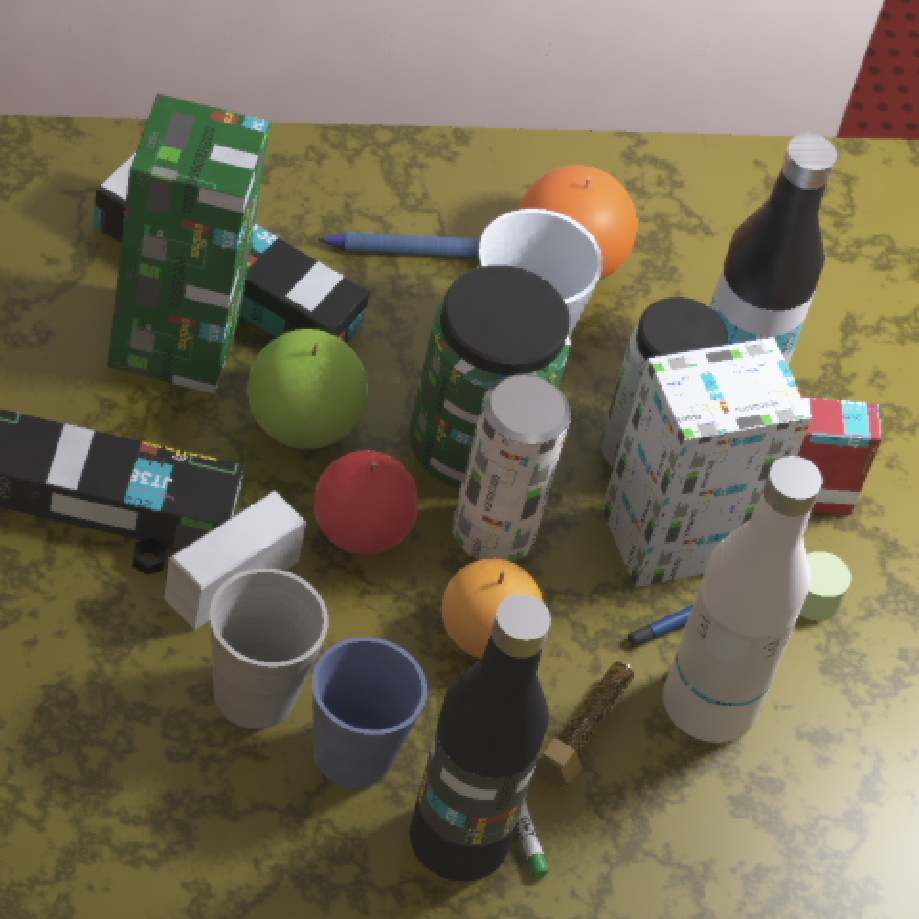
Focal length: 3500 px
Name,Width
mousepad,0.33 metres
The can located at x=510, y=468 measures 0.05 metres across.
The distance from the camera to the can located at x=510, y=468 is 2.11 metres.
